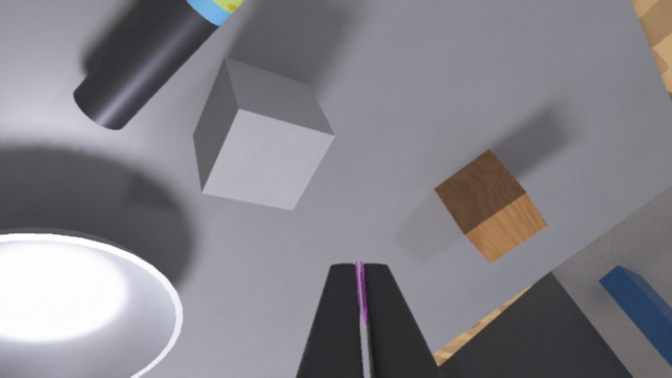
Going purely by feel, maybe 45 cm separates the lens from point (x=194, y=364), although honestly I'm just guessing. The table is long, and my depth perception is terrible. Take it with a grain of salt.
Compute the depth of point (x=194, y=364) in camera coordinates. Point (x=194, y=364) sits about 33 cm away.
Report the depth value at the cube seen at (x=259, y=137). Around 19 cm.
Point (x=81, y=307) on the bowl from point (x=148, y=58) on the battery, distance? Just about 15 cm.
